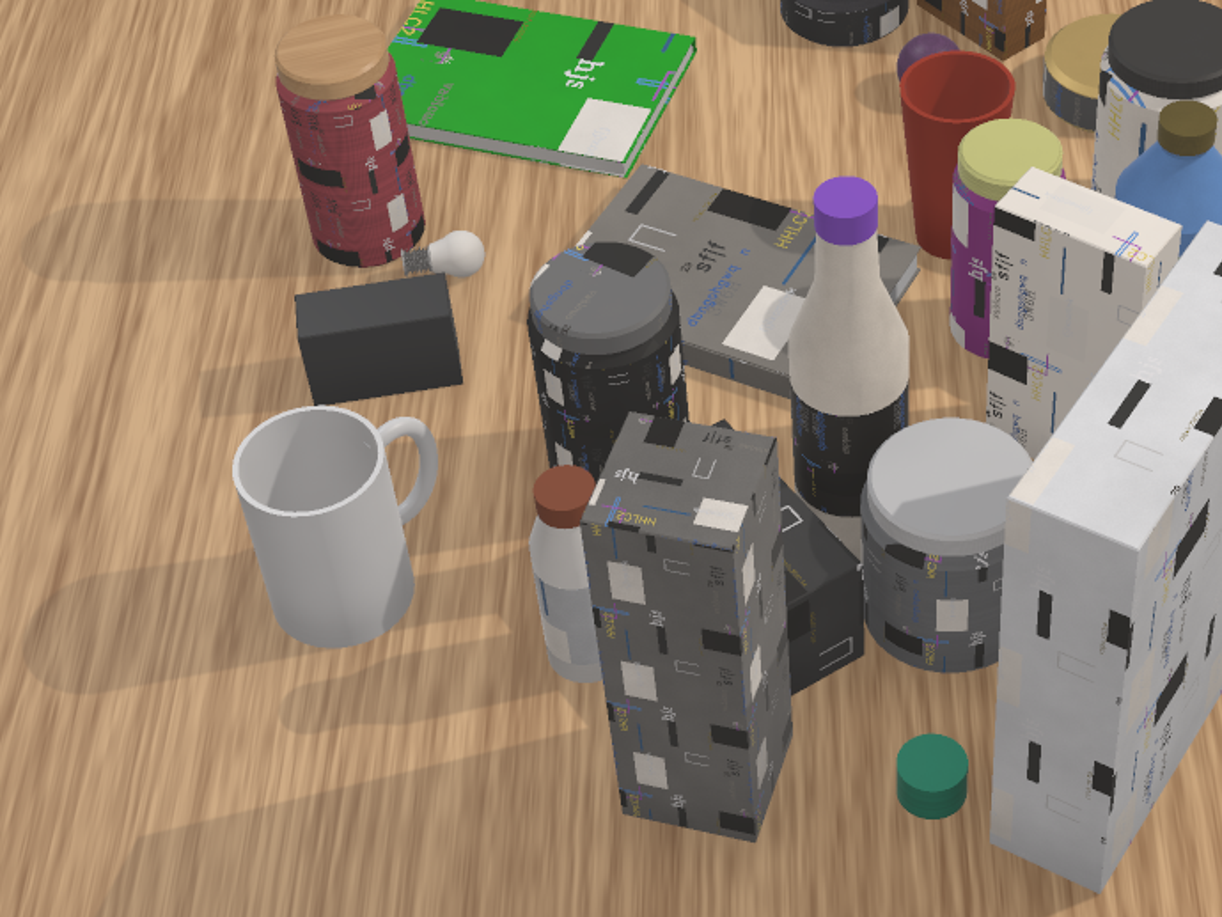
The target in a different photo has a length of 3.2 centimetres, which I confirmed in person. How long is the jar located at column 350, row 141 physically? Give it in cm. 15
